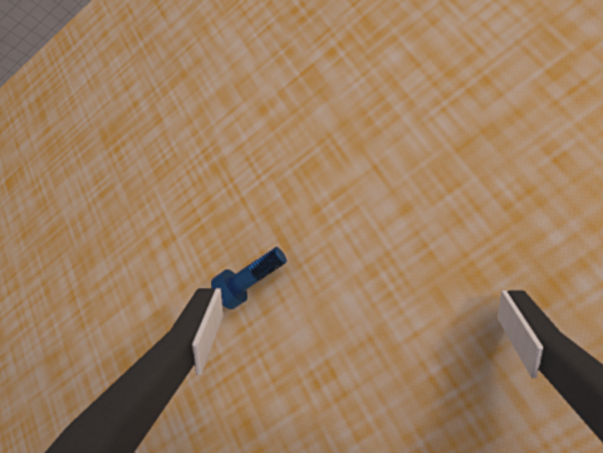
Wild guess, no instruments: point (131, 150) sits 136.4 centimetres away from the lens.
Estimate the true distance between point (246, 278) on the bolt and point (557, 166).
11.9 centimetres.
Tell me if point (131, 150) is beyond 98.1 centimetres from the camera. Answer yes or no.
No.
